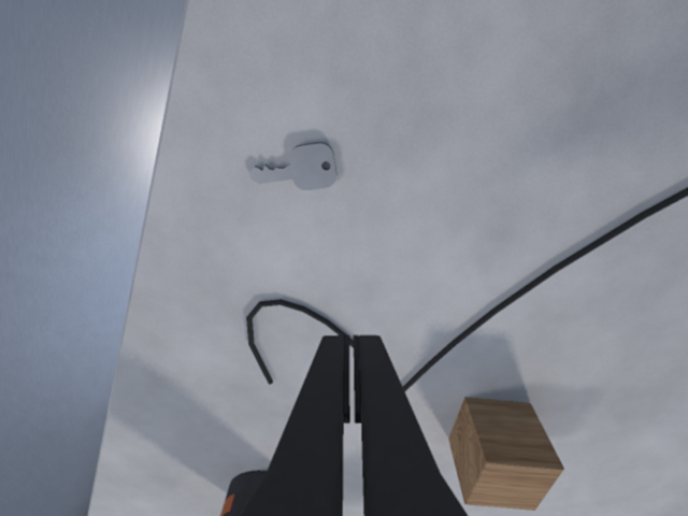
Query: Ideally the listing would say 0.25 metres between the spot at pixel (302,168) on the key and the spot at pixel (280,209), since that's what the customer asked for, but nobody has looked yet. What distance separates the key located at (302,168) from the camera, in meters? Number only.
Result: 0.158
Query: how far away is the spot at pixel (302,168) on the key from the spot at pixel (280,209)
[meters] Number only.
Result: 0.025
